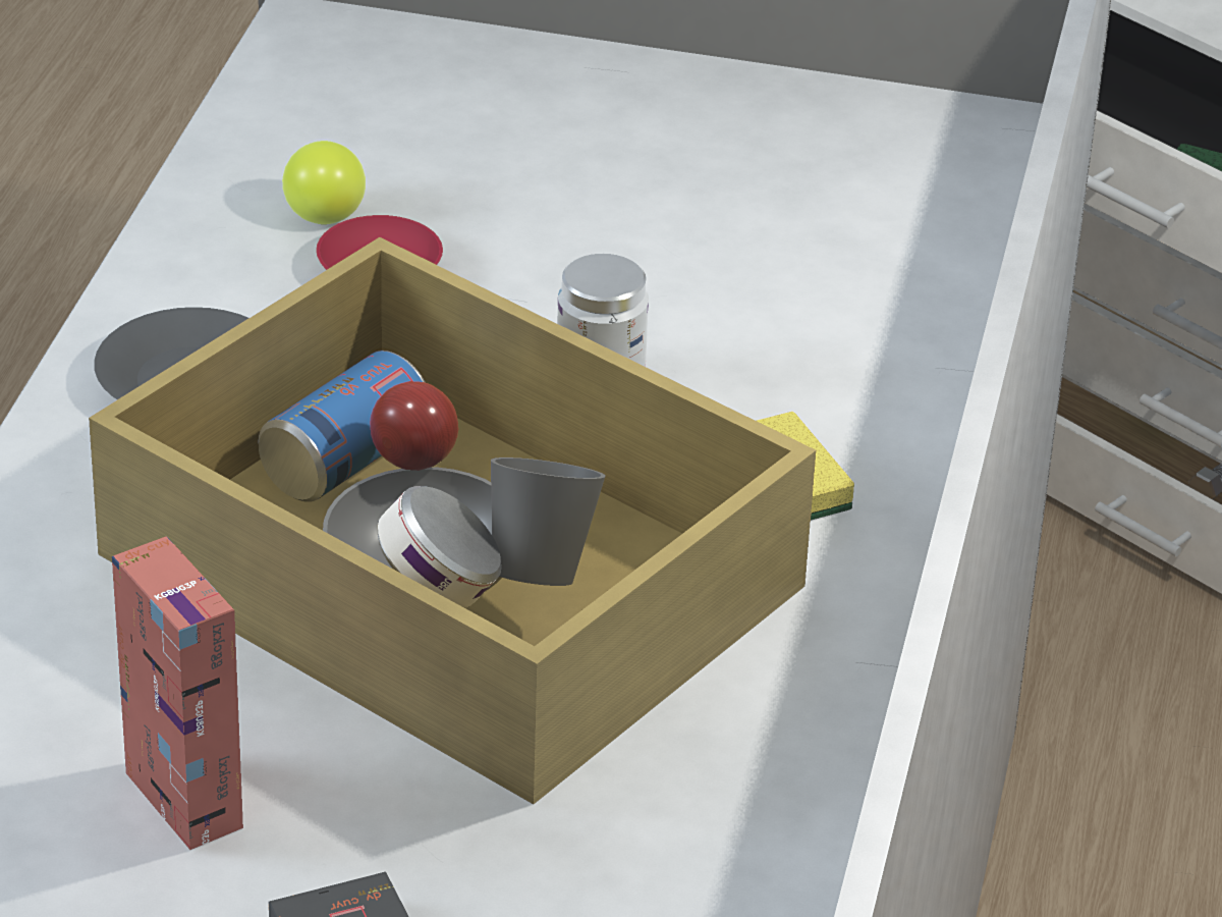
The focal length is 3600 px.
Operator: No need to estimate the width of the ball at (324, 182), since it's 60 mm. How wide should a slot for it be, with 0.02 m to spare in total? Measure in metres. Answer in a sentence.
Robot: That would be 0.08 m.
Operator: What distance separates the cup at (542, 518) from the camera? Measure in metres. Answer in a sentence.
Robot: The camera is 2.22 m from the cup at (542, 518).
